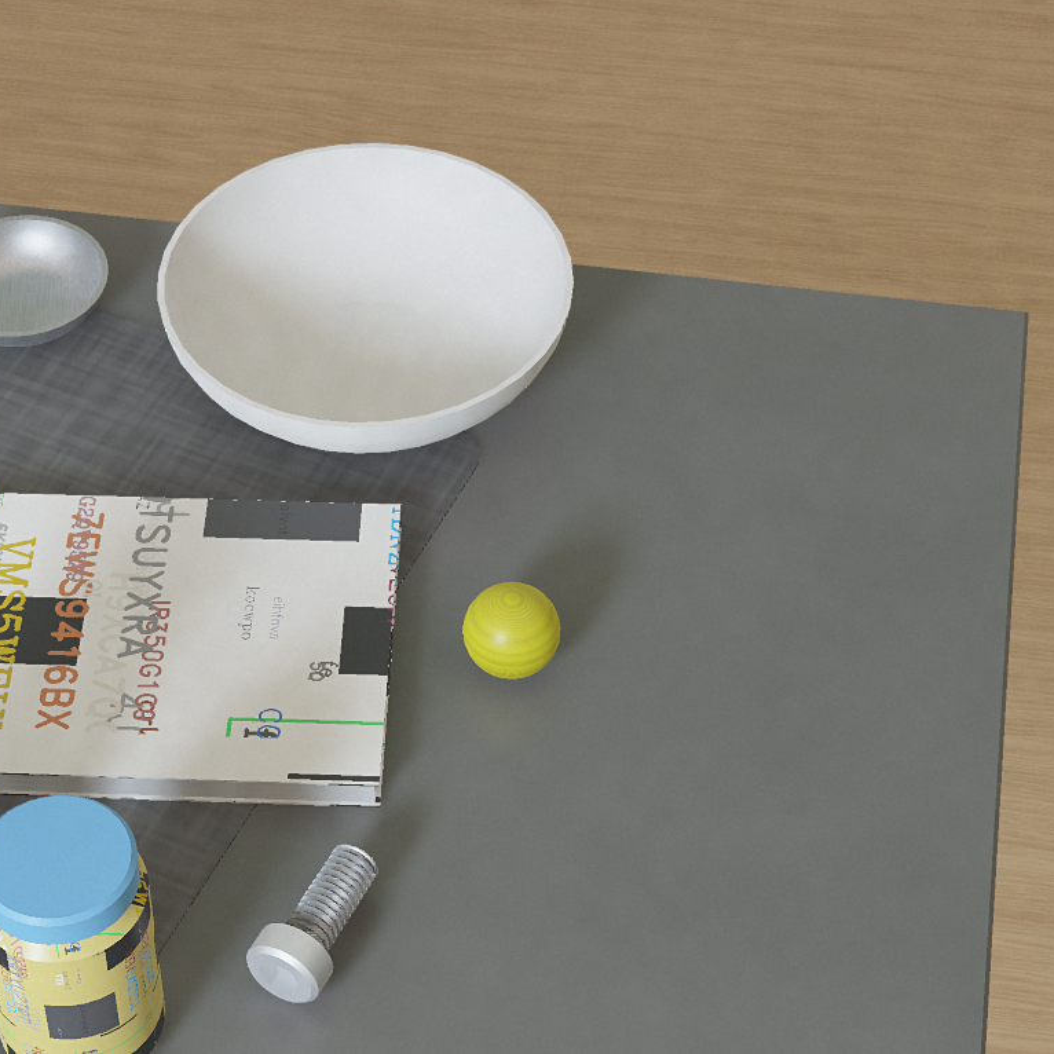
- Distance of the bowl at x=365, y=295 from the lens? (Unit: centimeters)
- Somewhere near 144.4 centimetres.
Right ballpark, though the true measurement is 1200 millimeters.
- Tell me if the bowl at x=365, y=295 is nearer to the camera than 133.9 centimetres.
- yes
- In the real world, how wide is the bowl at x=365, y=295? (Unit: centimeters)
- 15.2 centimetres wide.
